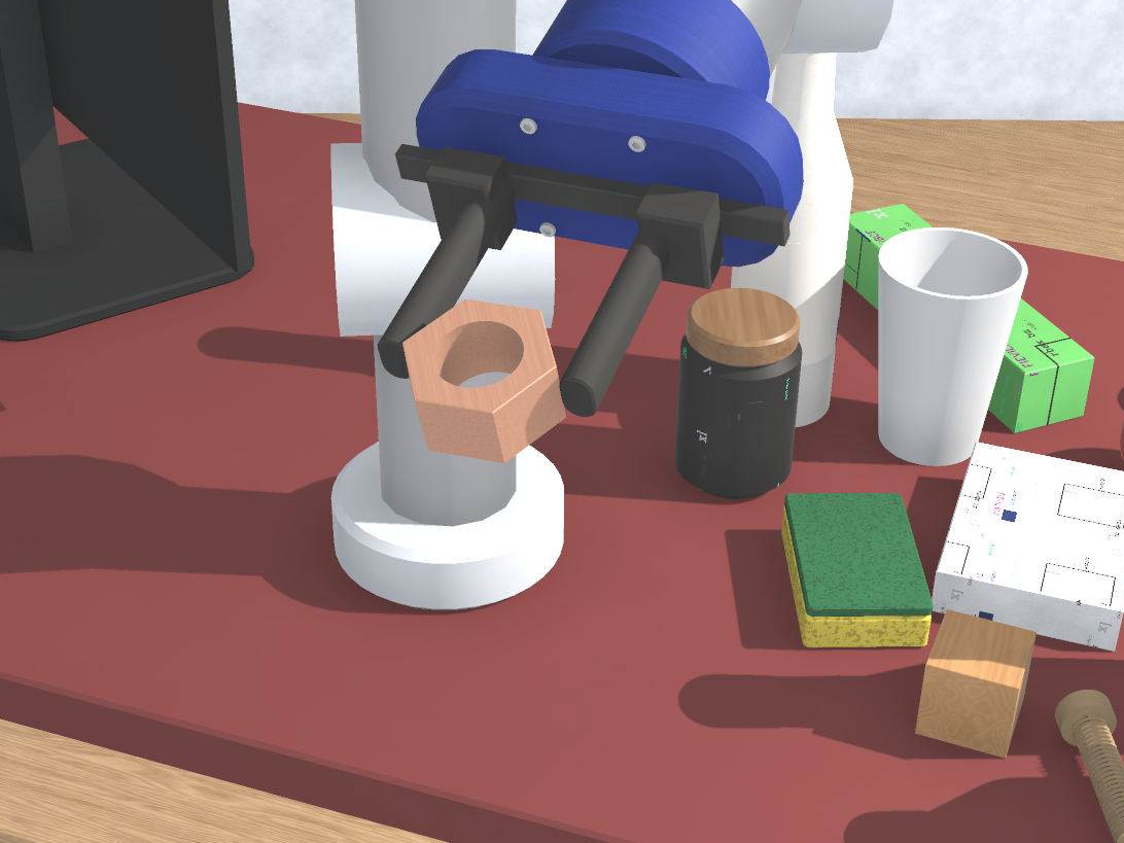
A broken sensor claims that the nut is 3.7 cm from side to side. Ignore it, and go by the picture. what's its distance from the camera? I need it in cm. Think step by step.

Real size ≈ 3.8 cm
Edge pixels: (414, 396), (555, 366)
Apparent size = √((555 − 414)² + (396 − 366)²) = 144 px
Focal length ≈ 1870 px
Depth = focal length × real size / apparent size = 1870 × 3.8 / 144 = 49.3 cm
